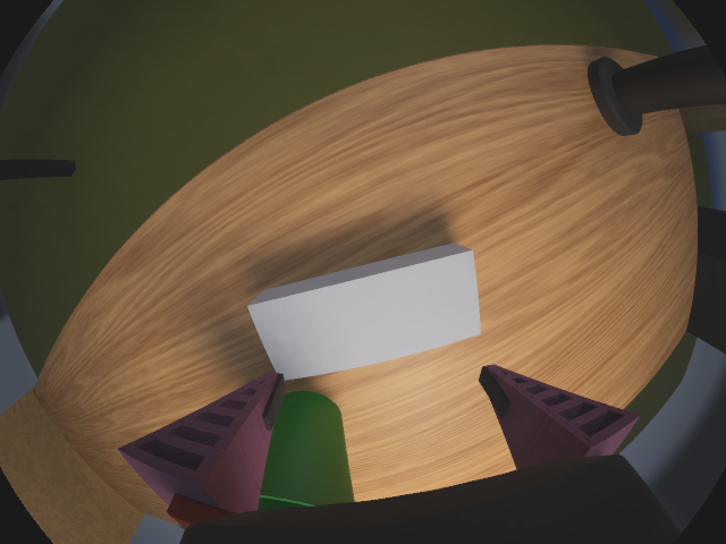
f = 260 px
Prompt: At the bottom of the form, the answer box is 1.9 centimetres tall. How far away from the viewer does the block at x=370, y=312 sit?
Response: Roughly 14.9 centimetres.

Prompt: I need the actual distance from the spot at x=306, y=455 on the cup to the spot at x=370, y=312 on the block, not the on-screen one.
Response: Roughly 9.9 centimetres.

